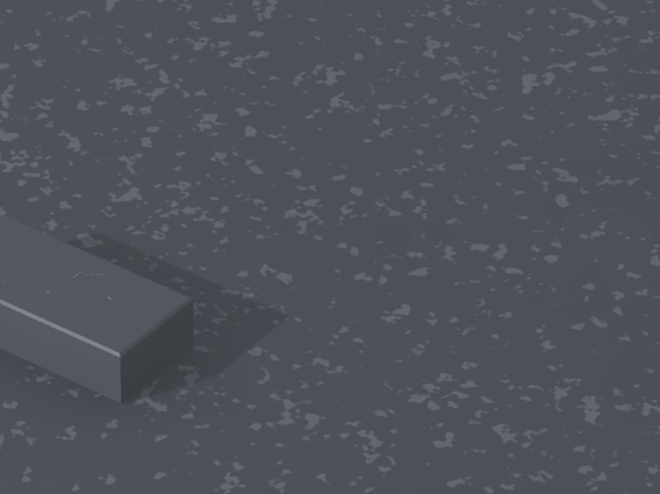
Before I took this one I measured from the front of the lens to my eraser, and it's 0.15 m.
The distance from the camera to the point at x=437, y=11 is 1.37 m.
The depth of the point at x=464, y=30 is 1.37 m.
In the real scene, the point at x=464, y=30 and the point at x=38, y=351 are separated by 0.19 m, point to point.
